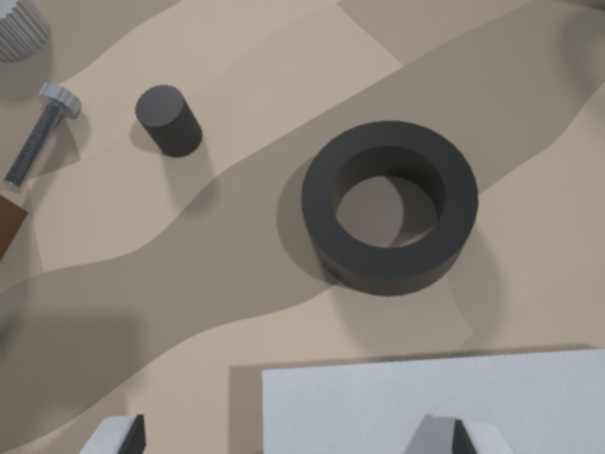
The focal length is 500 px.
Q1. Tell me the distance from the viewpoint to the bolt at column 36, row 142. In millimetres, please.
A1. 177

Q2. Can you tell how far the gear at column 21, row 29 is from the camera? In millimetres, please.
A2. 196

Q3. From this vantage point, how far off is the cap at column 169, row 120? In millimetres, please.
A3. 159

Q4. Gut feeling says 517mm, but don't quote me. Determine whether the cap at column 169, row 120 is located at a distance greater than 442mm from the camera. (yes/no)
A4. No.

